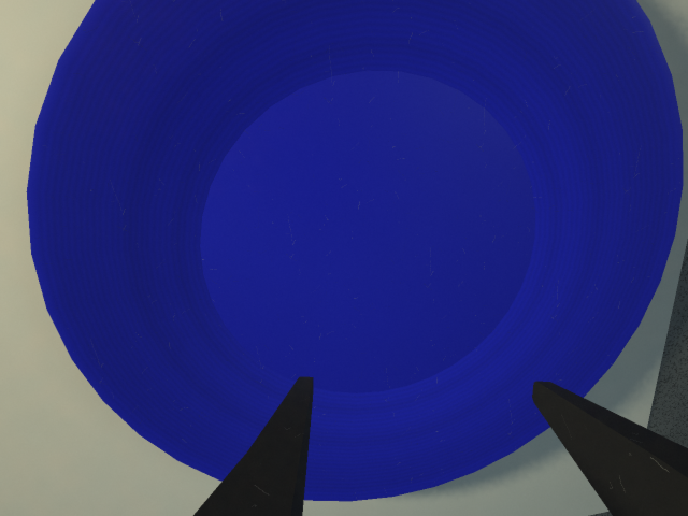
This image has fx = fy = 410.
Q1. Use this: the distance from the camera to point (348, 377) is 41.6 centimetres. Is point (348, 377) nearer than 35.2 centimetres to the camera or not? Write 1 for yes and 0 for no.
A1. 0

